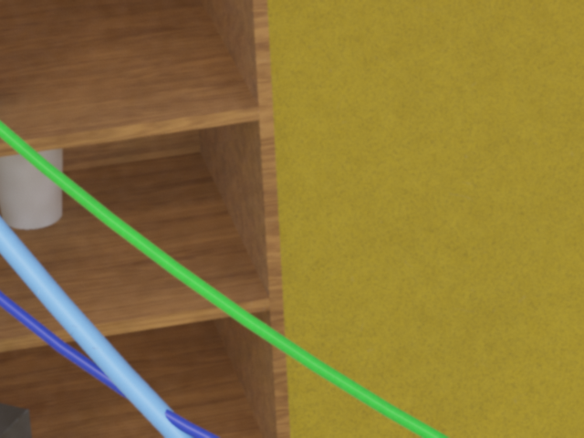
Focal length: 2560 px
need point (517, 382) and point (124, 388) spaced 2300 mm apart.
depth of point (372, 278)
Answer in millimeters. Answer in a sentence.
That's 2865 mm.
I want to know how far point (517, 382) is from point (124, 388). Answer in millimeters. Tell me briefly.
Roughly 2020 mm.
